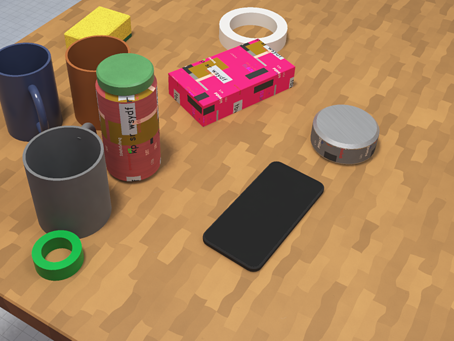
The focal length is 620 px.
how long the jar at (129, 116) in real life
155 mm
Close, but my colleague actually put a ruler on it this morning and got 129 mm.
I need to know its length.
129 mm
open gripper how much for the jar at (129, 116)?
54 mm
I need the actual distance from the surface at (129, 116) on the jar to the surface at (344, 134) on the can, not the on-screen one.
229 mm
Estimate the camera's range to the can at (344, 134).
647 mm
